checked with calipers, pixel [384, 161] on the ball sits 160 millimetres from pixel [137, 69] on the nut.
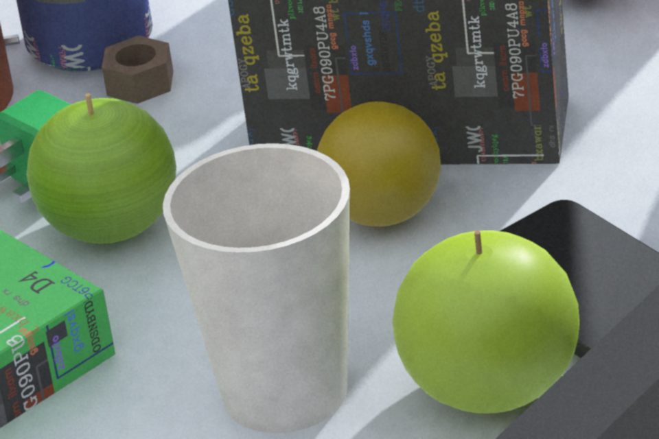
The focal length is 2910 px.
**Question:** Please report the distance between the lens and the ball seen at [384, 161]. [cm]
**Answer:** approx. 109.8 cm

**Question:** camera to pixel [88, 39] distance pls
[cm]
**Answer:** approx. 123.2 cm

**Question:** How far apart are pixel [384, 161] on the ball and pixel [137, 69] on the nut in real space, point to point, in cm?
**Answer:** 16 cm

